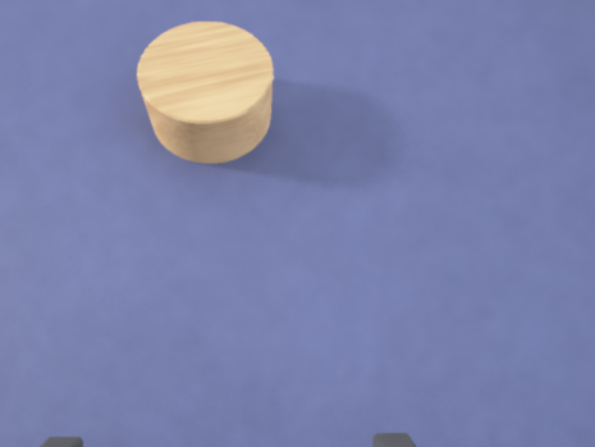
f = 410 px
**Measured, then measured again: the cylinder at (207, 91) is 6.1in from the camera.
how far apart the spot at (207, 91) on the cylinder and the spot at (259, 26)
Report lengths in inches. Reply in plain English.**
Straight line: 3in.

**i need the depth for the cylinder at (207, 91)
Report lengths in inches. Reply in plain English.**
It's 6.1in, as stated.

